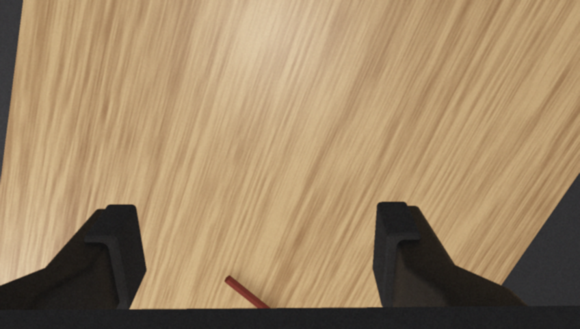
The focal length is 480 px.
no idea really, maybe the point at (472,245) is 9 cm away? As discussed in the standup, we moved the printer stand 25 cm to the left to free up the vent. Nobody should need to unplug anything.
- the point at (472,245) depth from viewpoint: 28 cm
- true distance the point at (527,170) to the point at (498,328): 22 cm
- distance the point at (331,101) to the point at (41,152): 15 cm
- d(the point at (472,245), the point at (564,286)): 7 cm
